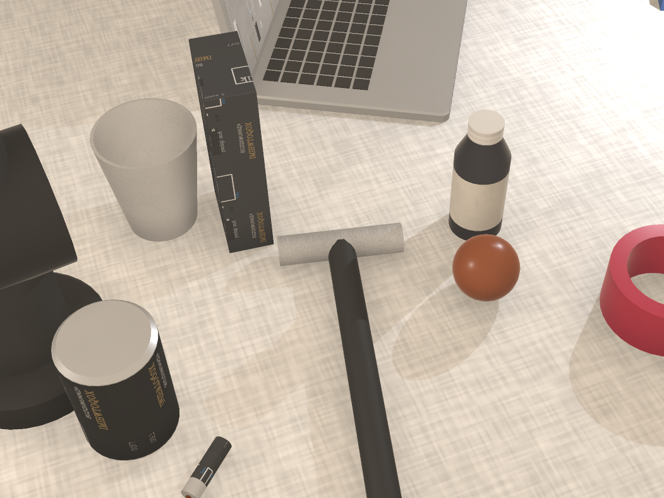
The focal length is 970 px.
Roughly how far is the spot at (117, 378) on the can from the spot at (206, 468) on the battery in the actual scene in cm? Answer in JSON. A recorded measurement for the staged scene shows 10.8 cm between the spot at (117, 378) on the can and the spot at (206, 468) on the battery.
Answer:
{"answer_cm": 10.8}
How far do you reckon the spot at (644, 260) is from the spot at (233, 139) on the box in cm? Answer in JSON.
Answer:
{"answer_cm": 36.5}
